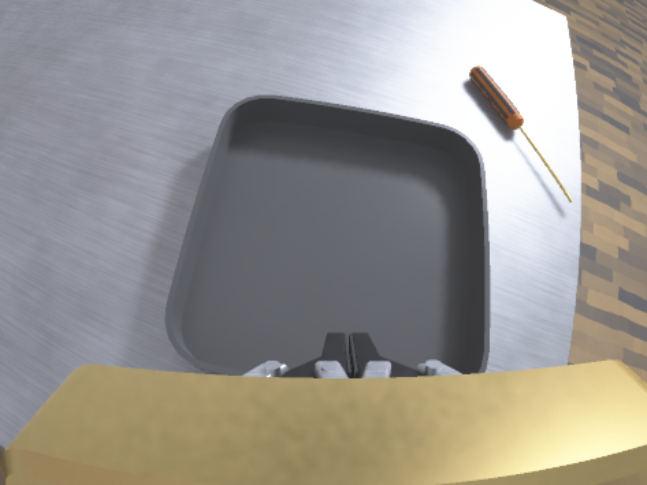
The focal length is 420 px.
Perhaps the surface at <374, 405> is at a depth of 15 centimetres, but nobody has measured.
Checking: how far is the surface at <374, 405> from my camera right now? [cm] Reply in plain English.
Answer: Roughly 6.7 centimeters.
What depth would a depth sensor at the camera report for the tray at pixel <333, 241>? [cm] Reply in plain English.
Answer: Roughly 28.1 centimeters from the viewpoint.
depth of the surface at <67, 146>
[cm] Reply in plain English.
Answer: 29.9 centimeters from the camera.
